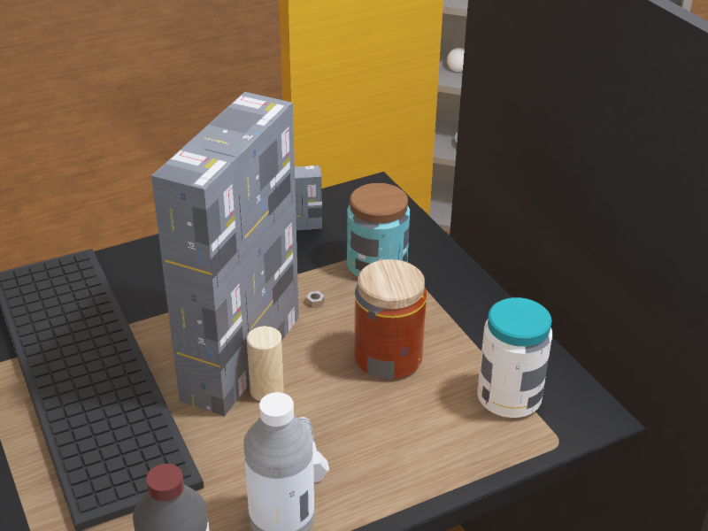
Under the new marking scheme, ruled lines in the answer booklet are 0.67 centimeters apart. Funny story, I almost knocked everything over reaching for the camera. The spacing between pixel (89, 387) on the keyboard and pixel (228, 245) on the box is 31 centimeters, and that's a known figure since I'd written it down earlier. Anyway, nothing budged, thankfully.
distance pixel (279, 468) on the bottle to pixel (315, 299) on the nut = 48 centimeters
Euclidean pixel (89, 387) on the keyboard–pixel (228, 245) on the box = 31 centimeters
